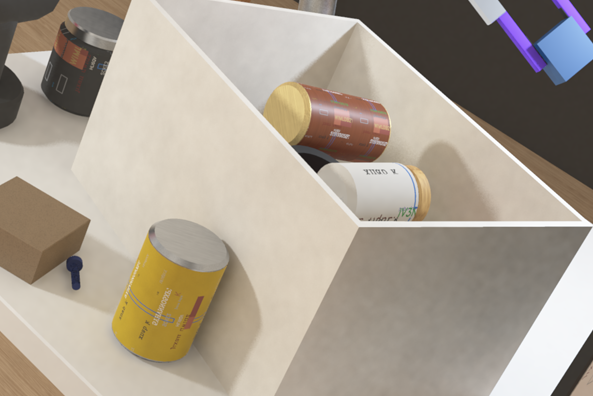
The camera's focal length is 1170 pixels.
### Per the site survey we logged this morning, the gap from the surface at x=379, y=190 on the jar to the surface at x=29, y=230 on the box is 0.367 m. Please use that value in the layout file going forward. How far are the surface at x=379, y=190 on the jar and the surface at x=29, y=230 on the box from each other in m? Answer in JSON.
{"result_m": 0.367}

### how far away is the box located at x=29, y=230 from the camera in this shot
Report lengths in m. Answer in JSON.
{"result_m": 1.22}

